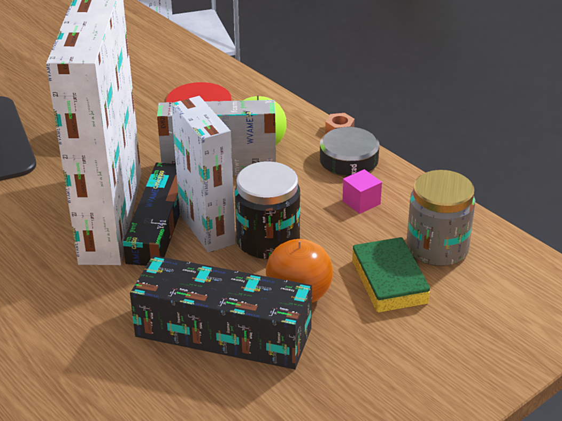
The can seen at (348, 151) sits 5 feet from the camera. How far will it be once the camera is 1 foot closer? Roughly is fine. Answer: That comes to 4 feet.
